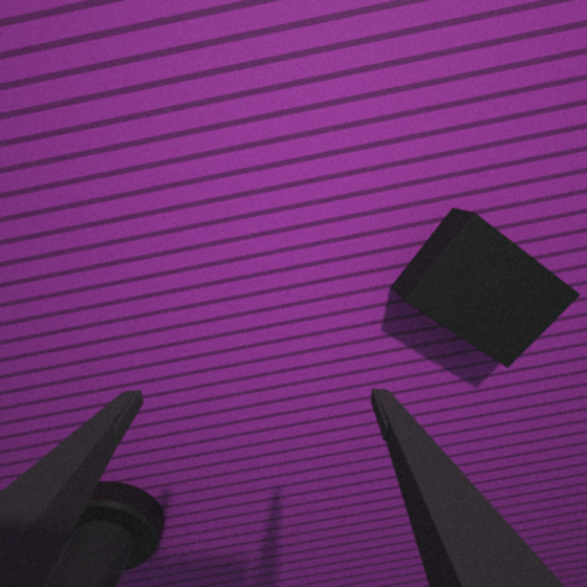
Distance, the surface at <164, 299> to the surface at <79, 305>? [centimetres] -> roughly 5.7 cm
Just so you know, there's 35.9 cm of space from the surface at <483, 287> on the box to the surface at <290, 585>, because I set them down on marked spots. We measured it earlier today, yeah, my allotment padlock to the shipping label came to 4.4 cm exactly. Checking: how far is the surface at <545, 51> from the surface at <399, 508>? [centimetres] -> roughly 36.3 cm
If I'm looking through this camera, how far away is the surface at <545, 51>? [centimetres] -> roughly 18.4 cm
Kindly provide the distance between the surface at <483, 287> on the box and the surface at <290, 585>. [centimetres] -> 35.9 cm
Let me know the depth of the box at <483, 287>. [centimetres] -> roughly 20.4 cm
